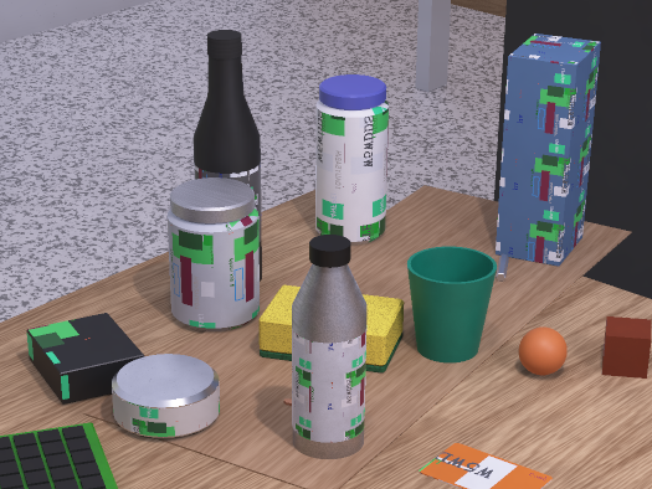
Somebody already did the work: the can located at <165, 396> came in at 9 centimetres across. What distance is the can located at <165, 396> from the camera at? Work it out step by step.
Physical size ≈ 9.0 cm (given)
Opposite edges: (112, 396), (219, 396)
Apparent size = 219 − 112 = 107 px
Focal length ≈ 1650 px
Distance from the camera = focal length × physical size ÷ apparent size = 1650 × 9.0 ÷ 107 = 138.8 cm
